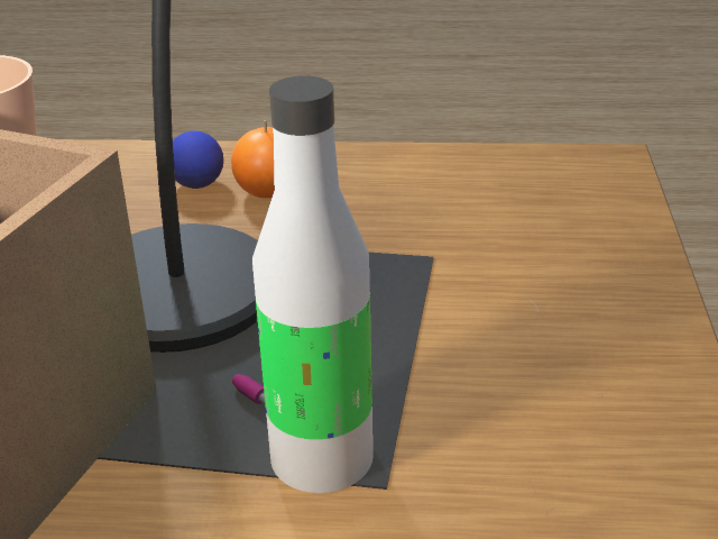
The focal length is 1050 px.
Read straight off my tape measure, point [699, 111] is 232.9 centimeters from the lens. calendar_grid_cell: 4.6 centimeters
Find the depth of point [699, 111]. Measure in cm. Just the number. 232.9
